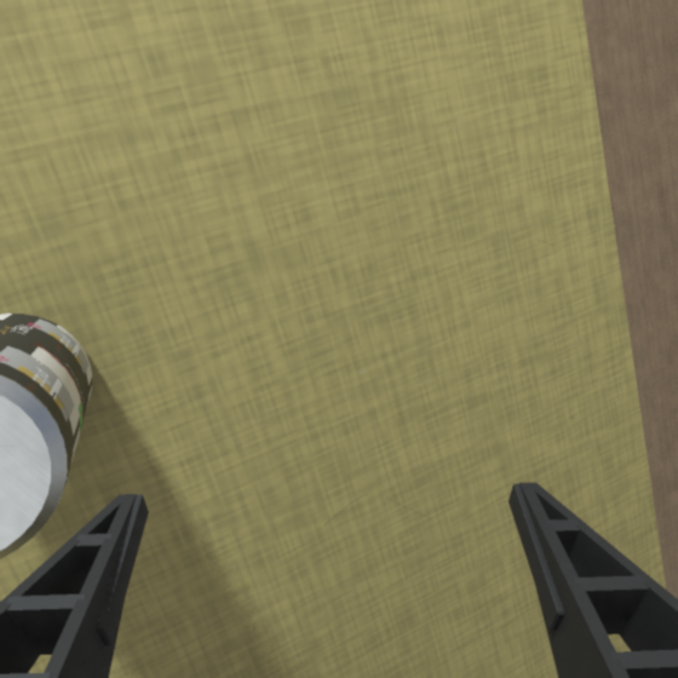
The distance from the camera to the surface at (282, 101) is 295 millimeters.
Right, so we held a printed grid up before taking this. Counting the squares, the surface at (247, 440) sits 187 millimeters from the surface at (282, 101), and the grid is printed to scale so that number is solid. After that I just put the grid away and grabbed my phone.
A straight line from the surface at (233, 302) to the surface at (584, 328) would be 246 millimeters long.
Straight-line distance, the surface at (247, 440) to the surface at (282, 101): 187 millimeters.
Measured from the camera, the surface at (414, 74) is 317 millimeters away.
